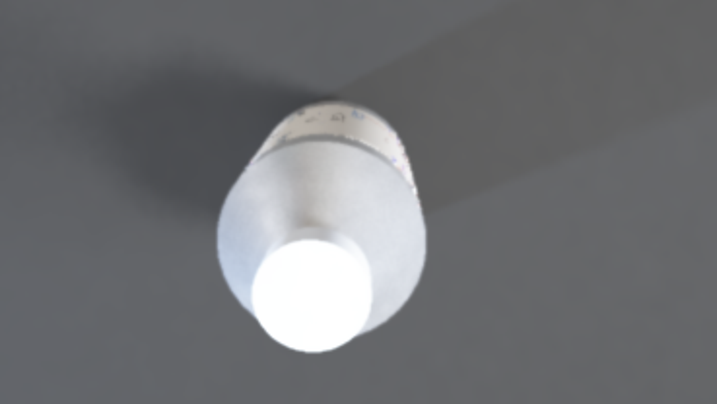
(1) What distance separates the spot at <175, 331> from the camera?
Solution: 352 millimetres.
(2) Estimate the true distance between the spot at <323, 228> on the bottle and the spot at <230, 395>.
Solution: 188 millimetres.
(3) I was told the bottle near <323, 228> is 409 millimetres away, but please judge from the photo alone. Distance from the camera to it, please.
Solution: 201 millimetres.
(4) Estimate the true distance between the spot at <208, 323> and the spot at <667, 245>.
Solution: 212 millimetres.
